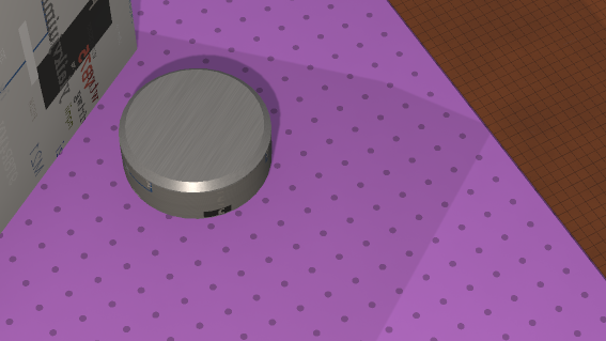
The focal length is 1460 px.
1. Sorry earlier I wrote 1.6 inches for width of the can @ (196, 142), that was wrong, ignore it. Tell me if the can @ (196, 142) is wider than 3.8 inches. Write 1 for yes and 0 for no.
0
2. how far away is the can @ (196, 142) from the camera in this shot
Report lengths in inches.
Around 31.5 inches.
